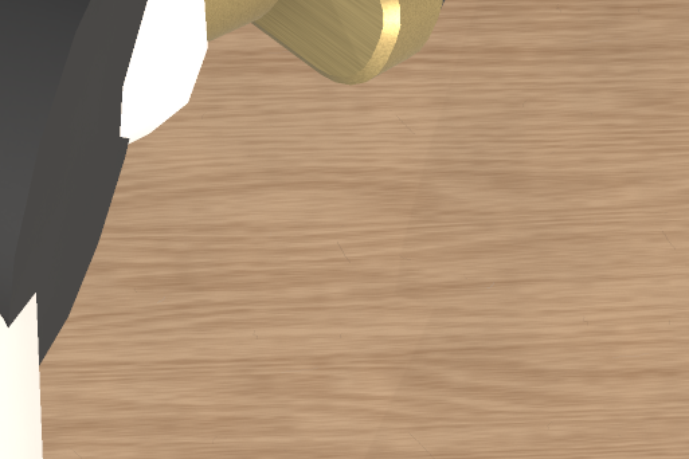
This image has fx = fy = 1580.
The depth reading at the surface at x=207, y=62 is 82.1 centimeters.
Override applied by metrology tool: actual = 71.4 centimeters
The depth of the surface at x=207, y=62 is 71.4 centimeters.
